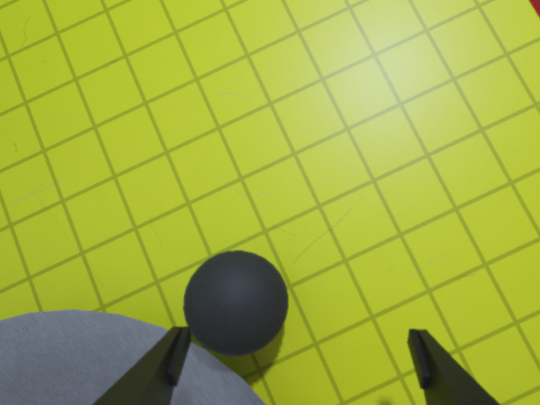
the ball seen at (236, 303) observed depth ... 6.1 inches.
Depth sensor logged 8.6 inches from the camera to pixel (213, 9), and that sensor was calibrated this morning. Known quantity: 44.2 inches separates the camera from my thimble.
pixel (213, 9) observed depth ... 8.6 inches.
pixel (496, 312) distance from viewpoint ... 7.1 inches.
